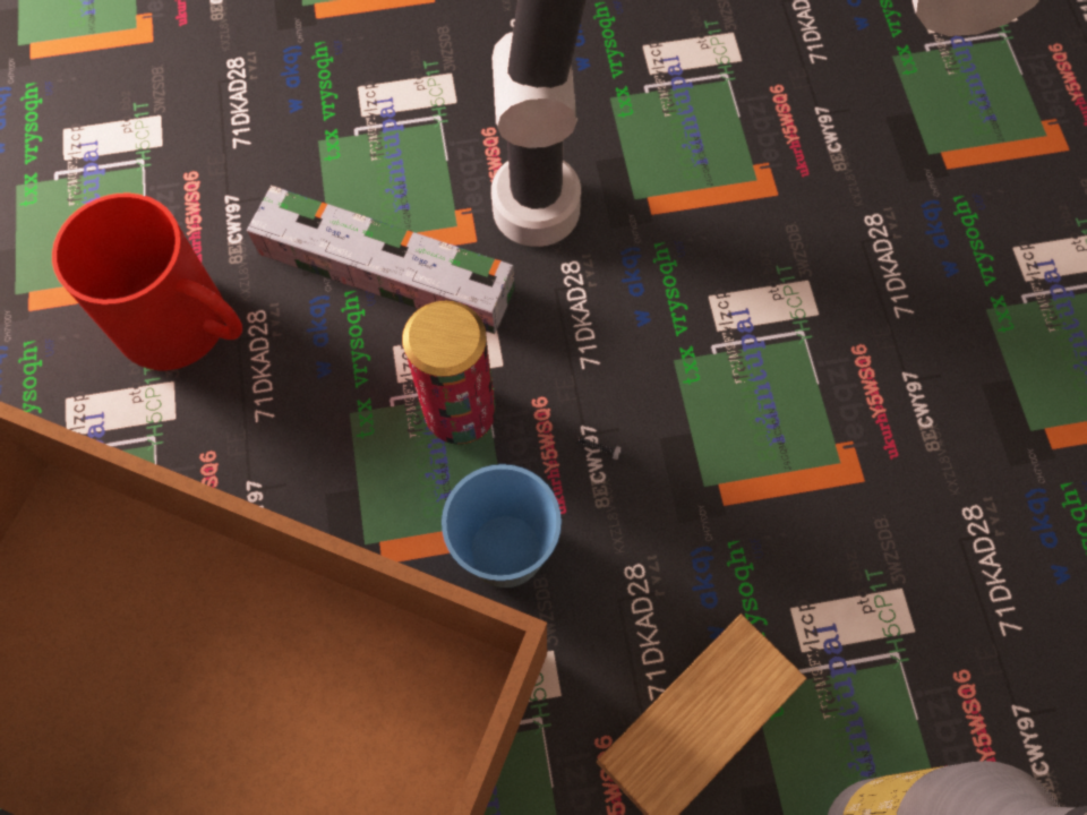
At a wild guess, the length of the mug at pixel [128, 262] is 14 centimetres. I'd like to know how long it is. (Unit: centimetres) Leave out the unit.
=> 13.6
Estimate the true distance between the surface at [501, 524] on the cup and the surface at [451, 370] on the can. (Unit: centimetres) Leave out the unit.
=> 14.6
